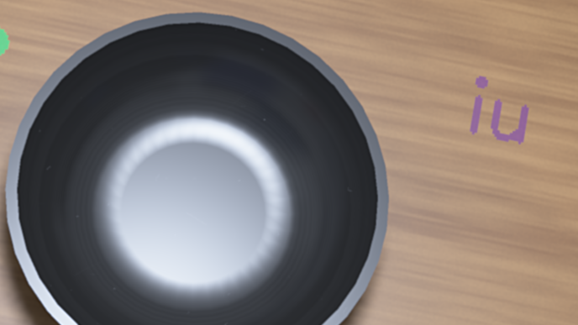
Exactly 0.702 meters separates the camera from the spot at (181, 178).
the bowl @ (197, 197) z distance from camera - 0.701 meters
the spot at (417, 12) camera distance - 0.73 meters
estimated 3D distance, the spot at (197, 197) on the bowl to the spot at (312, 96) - 0.046 meters
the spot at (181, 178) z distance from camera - 0.702 meters
